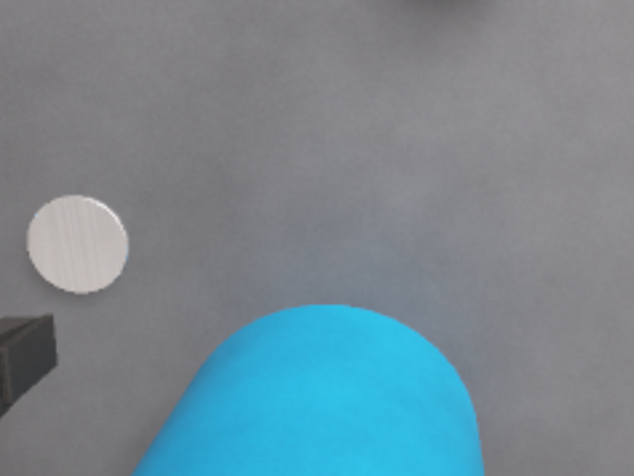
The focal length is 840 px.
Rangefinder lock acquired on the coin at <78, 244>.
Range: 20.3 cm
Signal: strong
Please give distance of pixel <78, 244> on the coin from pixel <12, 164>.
2.3 cm
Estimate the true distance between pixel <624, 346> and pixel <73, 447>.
13.7 cm
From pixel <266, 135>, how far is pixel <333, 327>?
4.6 cm
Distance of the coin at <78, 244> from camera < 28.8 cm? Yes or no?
yes
